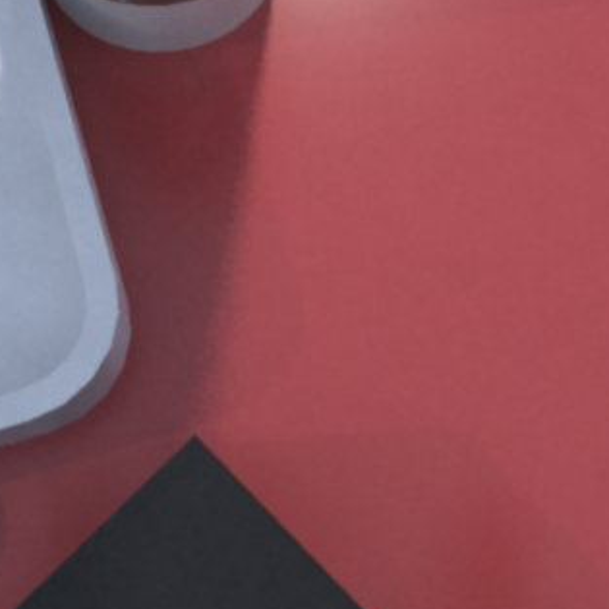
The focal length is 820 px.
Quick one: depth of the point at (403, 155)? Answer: 16.1 cm or so.
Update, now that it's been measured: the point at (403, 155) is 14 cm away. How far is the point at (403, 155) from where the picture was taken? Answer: It's 14 cm away.
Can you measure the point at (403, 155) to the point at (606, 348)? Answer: It comes to 4.5 cm.
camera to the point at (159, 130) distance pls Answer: Depth: 13.8 cm.
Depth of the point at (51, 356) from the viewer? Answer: 12.4 cm from the camera.
